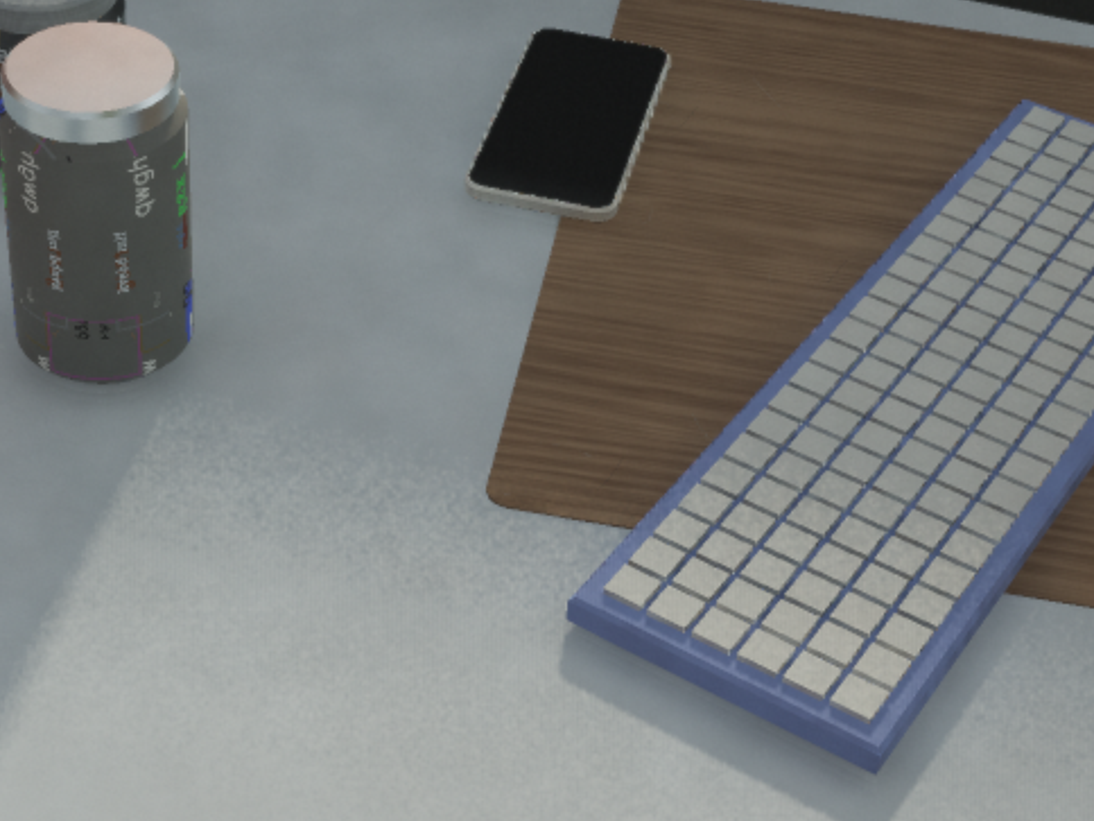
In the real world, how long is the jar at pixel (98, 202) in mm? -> 149 mm
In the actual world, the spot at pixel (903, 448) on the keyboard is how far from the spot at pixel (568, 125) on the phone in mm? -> 270 mm
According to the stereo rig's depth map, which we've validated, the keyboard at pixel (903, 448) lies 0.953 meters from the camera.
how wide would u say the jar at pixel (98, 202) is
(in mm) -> 73 mm
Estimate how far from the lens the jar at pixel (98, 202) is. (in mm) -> 923 mm
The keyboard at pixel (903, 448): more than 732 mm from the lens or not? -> Yes
